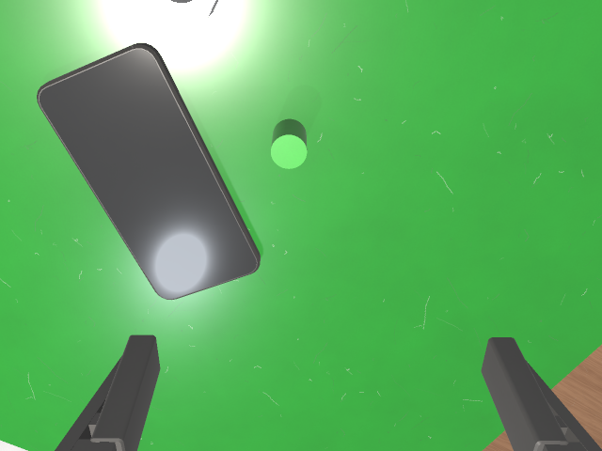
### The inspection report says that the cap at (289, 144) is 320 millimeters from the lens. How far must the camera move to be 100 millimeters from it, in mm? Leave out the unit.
220

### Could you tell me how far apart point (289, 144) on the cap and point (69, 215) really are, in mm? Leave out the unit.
163

